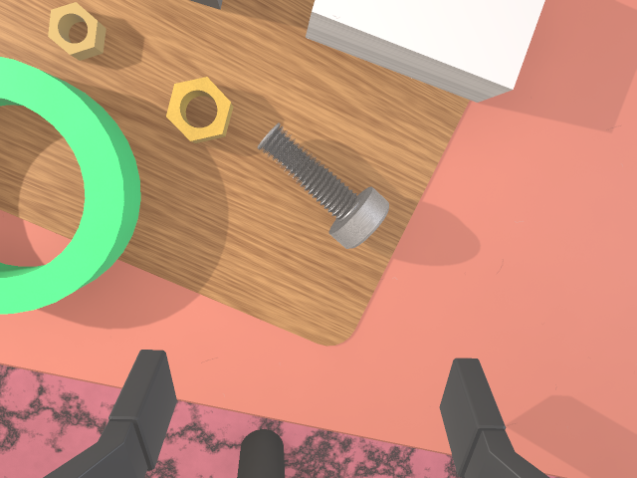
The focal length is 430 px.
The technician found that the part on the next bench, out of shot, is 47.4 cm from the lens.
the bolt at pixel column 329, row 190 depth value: 19.7 cm.
